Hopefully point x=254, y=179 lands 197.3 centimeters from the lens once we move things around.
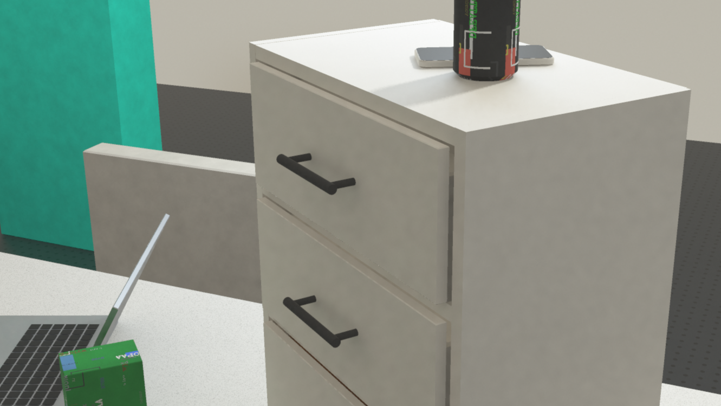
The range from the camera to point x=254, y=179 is 247.2 centimeters.
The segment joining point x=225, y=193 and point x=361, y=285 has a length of 149.5 centimeters.
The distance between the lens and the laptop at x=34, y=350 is 159.2 centimeters.
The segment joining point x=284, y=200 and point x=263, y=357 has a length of 46 centimeters.
